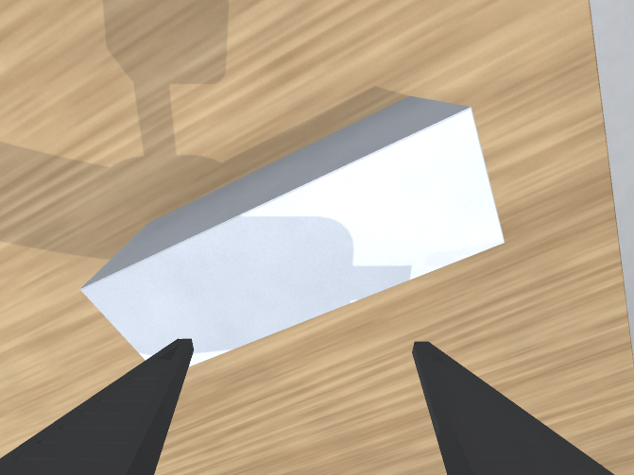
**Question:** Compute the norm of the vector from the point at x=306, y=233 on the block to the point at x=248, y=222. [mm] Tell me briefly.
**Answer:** Around 20 mm, point to point.

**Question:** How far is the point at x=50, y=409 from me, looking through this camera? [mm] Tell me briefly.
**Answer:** Estimated at 239 mm.

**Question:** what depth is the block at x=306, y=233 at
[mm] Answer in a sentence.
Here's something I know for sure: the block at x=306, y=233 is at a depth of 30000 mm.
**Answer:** That 30000 mm doesn't fit this picture. I'd estimate 118 mm.

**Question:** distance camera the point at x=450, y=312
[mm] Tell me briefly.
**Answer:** 217 mm or so.

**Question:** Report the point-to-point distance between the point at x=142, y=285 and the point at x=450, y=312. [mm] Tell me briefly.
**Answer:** approx 178 mm

